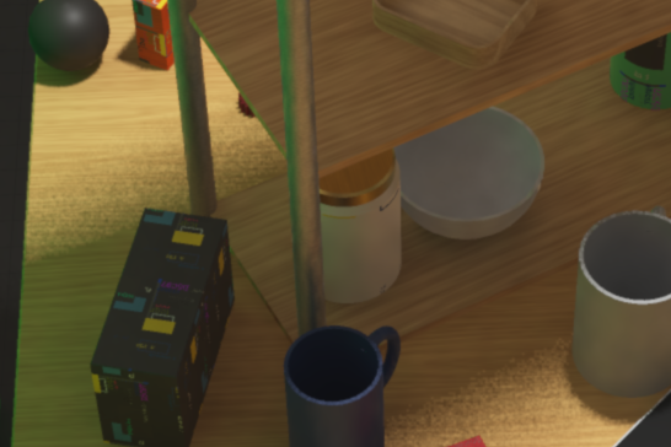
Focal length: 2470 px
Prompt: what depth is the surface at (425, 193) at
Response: 1.96 m

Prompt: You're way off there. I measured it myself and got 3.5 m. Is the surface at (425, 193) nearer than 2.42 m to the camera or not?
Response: No

